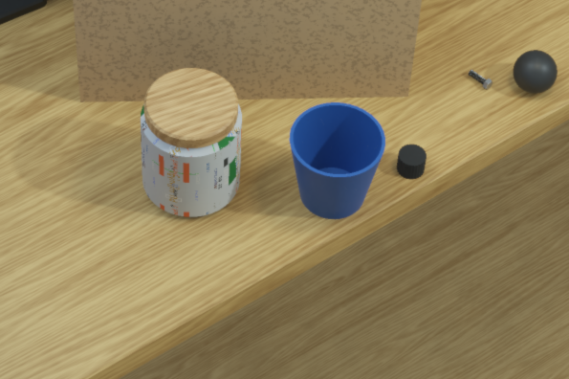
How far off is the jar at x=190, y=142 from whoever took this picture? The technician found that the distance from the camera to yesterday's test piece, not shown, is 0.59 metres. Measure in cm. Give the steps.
Physical size ≈ 12.9 cm
Edges: (191, 68), (191, 216)
Size in the image = 216 - 68 = 148 px
Focal length ≈ 1810 px
Depth = focal length × physical size / size in the image = 1810 × 12.9 / 148 = 157.8 cm
